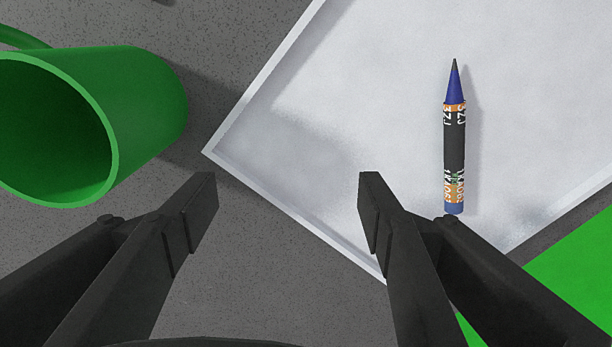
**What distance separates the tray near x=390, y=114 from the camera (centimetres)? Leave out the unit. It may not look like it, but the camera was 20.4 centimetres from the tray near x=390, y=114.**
20.4

